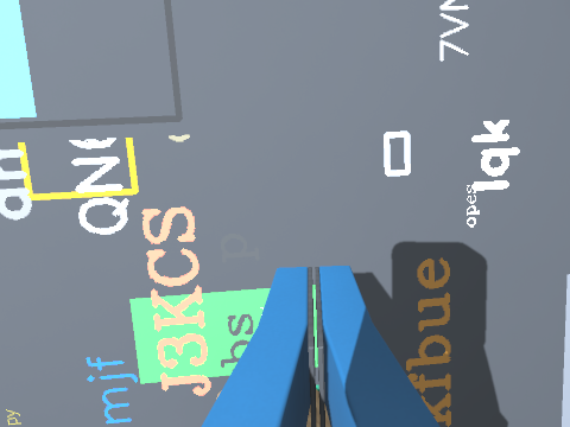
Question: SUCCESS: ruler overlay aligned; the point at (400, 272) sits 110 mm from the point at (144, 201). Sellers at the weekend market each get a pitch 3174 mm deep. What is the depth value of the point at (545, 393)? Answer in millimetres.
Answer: The depth is 153 mm.

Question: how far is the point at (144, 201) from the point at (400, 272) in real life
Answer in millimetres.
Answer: Straight line: 110 mm.

